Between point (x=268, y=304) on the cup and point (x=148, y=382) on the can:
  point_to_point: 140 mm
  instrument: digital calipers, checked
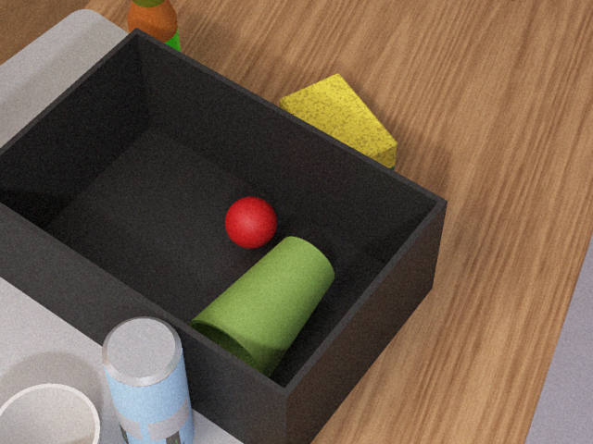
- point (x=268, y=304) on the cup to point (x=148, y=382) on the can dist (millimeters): 140
